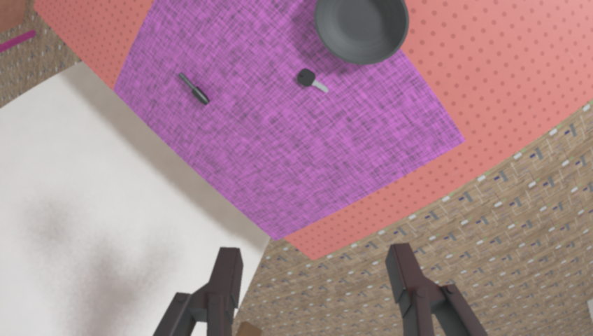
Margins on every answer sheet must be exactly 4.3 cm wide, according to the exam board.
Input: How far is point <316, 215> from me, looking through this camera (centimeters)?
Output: 45.1
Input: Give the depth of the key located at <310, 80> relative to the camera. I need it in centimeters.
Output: 32.2
